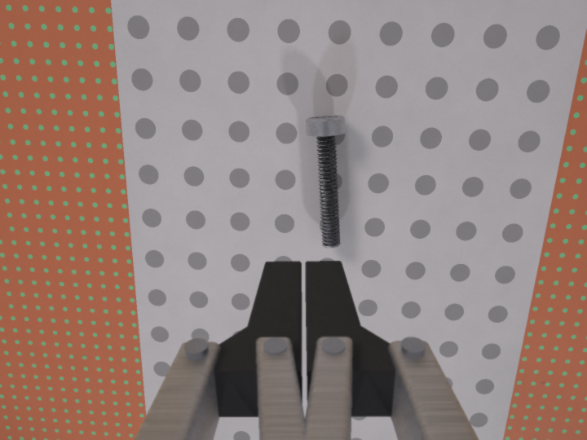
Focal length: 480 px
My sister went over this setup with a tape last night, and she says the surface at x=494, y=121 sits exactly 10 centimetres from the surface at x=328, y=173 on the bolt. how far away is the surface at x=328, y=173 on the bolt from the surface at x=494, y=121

10 centimetres.

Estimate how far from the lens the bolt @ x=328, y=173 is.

About 27.3 centimetres.

